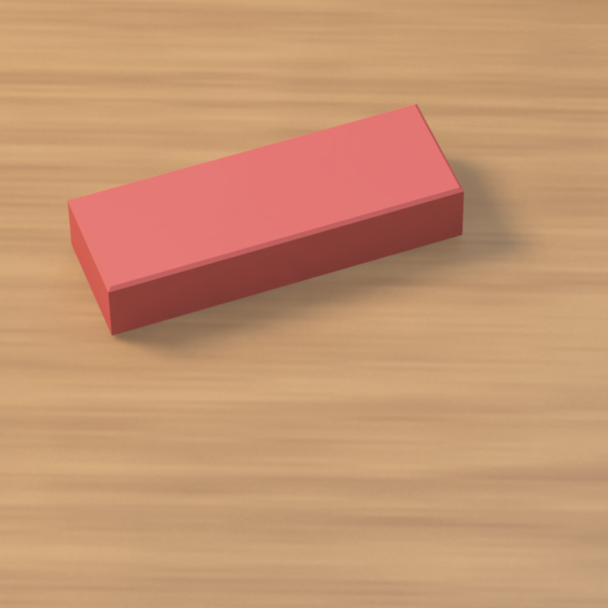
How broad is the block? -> About 3.2 cm.
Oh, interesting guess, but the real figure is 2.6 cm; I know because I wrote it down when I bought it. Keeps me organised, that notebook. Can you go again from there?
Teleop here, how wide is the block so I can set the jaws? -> 2.6 cm
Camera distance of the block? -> That's 63.5 cm.
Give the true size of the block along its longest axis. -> 6.9 cm end to end.
